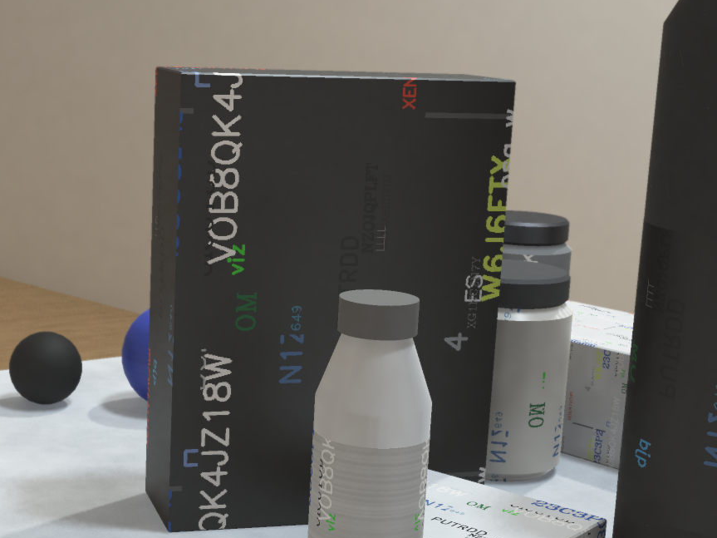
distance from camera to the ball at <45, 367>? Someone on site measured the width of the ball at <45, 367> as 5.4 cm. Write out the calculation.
True size = 5.4 cm (given)
Endpoints: (9, 368), (81, 368)
Size in pixels = 81 - 9 = 72 px
Focal length ≈ 1380 px
Distance = focal length * true size / size in pixels = 1380 * 5.4 / 72 = 103.5 cm
